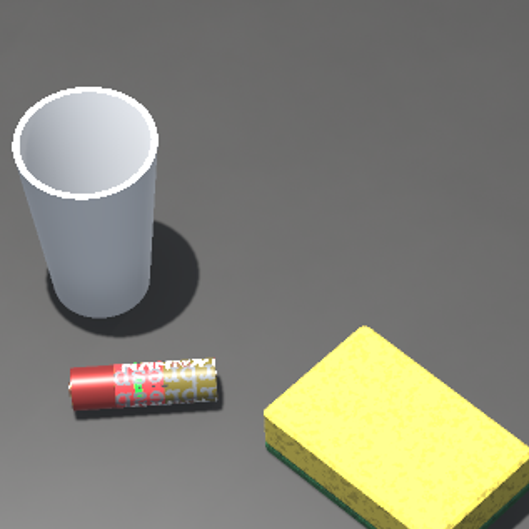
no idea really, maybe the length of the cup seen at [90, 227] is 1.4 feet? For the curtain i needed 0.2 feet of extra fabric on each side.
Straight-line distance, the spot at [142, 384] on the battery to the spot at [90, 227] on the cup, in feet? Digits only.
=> 0.3
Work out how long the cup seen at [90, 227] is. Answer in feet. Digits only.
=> 0.4
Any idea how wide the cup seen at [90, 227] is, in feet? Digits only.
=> 0.2
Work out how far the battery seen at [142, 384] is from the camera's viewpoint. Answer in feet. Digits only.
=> 5.1
